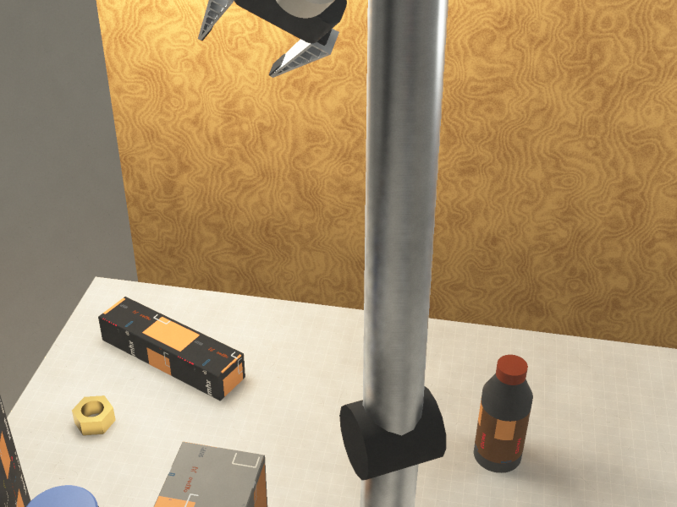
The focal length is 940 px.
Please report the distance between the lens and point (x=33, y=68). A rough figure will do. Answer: 148 in
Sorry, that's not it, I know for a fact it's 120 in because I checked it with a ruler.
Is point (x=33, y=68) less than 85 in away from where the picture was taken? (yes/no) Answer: no
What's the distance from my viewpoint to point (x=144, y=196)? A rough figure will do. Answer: 43 in
